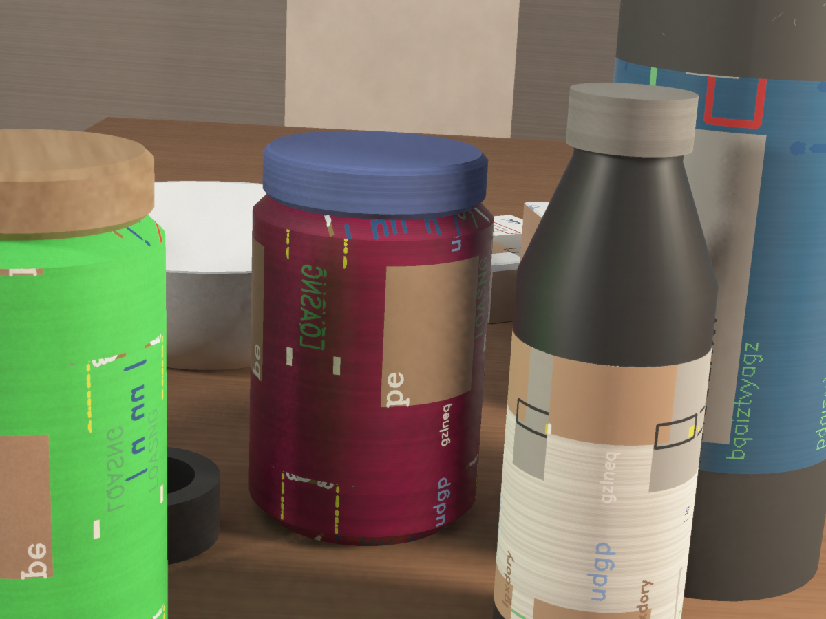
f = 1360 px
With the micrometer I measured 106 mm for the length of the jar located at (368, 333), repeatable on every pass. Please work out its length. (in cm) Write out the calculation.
Physical size ~ 10.6 cm, as given
So the length is 10.6 cm.
